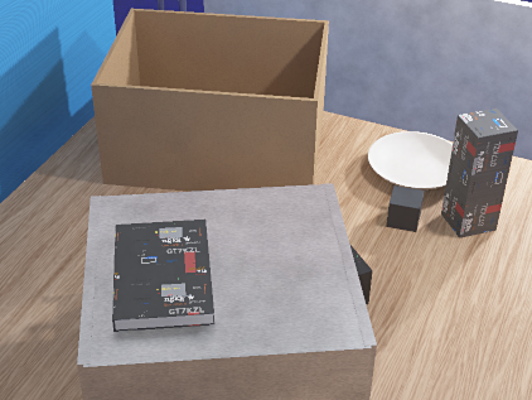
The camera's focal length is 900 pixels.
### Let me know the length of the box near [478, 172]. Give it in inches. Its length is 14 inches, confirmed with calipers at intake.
14

